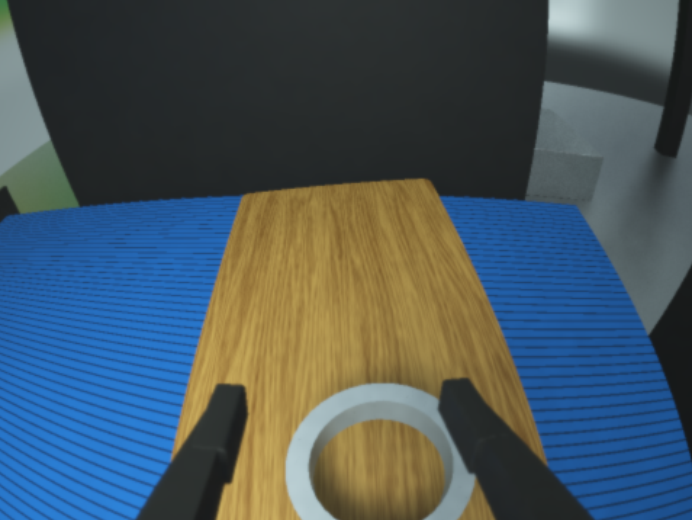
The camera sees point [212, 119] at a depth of 58.6 centimeters.
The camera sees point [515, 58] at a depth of 46.8 centimeters.
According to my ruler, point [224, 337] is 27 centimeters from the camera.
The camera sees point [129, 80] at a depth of 53.2 centimeters.
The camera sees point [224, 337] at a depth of 27 centimeters.
